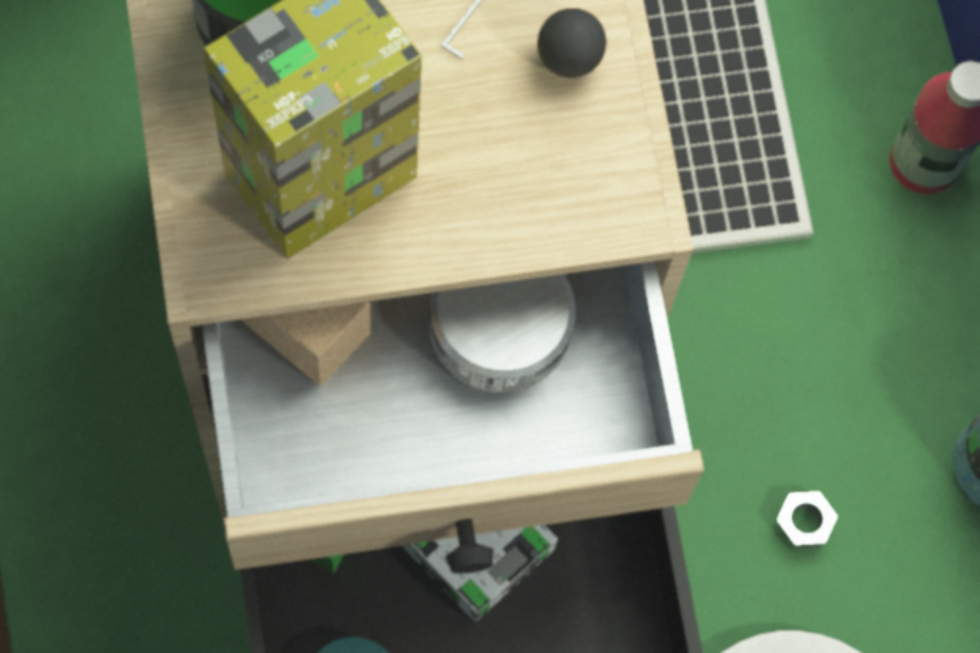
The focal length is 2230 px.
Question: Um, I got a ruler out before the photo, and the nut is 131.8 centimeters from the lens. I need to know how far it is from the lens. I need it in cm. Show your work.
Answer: Distance from the camera ≈ 131.8 cm (your figure)
So the depth is 131.8 cm.
